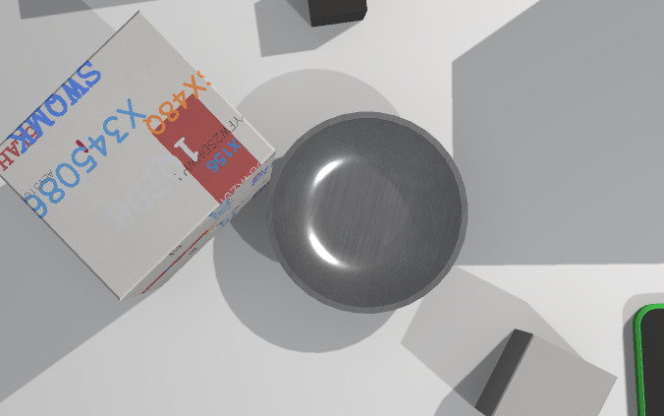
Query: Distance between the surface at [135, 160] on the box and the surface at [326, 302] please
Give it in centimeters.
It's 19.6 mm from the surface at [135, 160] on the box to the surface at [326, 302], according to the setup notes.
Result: I think there's been a mix-up: it looks like 19.6 cm, not 19.6 mm.
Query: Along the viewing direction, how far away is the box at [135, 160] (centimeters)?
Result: approximately 43.9 cm
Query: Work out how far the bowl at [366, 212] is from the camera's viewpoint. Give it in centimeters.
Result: approximately 63.8 cm
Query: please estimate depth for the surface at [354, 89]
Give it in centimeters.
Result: approximately 64.4 cm
